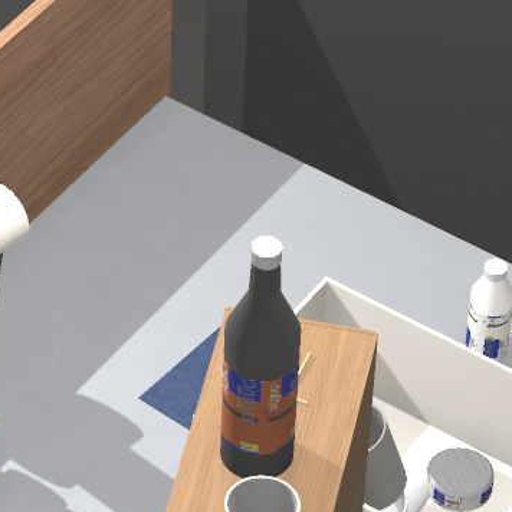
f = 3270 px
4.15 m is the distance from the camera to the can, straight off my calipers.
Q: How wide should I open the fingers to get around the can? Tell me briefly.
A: 0.08 m
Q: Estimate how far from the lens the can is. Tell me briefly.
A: From what you told me, 4.15 m.
